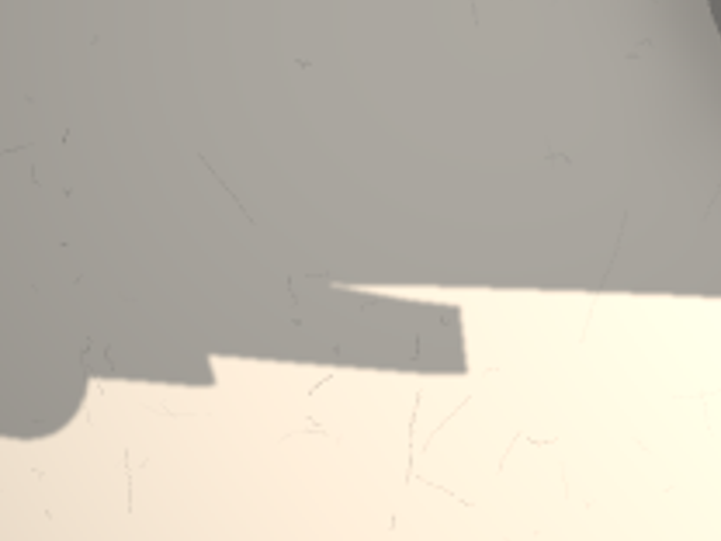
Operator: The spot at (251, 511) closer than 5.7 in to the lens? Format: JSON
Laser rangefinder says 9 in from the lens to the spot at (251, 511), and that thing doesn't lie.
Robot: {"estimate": false}
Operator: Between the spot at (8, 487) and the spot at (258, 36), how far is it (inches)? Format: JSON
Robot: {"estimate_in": 7.7}
